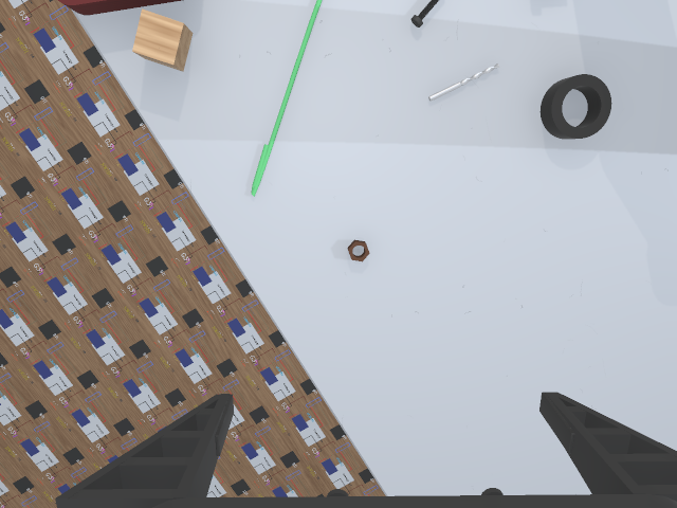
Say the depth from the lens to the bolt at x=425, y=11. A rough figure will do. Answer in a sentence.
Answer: Measured from the camera, the bolt at x=425, y=11 is 15 in away.
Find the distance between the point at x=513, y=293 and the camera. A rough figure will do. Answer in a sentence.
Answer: The point at x=513, y=293 has a depth from the camera of 17 in.
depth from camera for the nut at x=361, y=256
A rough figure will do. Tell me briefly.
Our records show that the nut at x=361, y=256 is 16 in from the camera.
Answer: The nut at x=361, y=256 sits 16 in from the camera.
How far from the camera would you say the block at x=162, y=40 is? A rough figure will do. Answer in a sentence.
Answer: Relative to the camera, the block at x=162, y=40 sits at a depth of 13 in.
